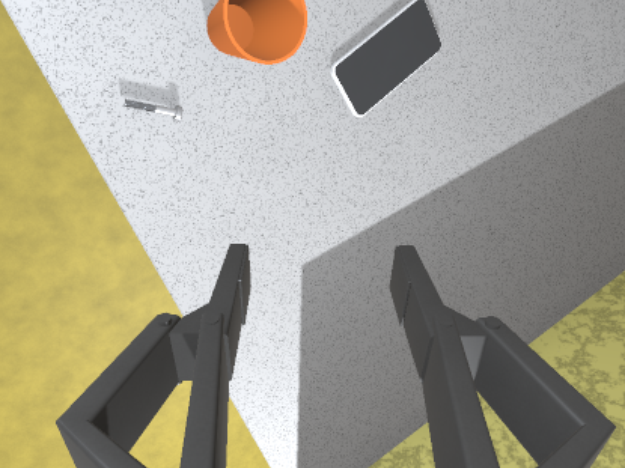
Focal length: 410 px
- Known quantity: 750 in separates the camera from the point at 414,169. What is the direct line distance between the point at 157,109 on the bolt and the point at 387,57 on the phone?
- Close to 10.7 in.
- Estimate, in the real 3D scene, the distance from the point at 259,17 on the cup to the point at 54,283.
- ~36.1 in
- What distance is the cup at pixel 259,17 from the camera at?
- The cup at pixel 259,17 sits about 15.2 in away.
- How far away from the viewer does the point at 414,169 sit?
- About 22.4 in, going by the photo. Is 750 in a typo?
